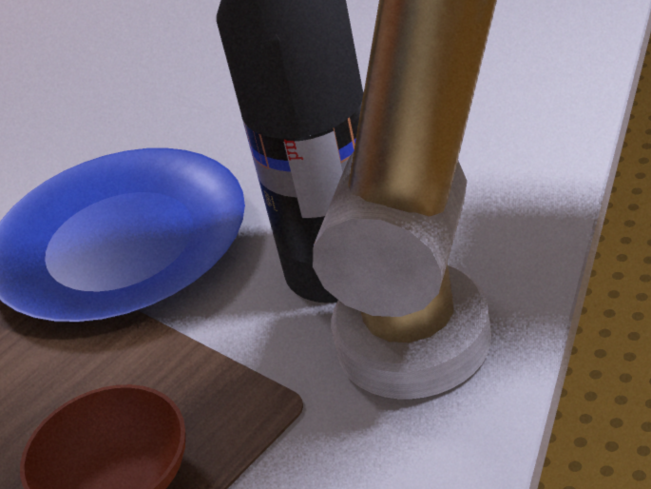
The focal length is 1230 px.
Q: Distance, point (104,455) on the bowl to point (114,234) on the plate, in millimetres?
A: A string stretched from point (104,455) on the bowl to point (114,234) on the plate would measure 244 mm.
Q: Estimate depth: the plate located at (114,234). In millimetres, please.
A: The depth of the plate located at (114,234) is 1039 mm.
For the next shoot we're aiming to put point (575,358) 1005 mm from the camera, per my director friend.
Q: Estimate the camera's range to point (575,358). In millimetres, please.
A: Relative to the camera, point (575,358) sits at a depth of 1999 mm.
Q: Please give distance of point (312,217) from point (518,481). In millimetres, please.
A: From point (312,217) to point (518,481) it is 238 mm.
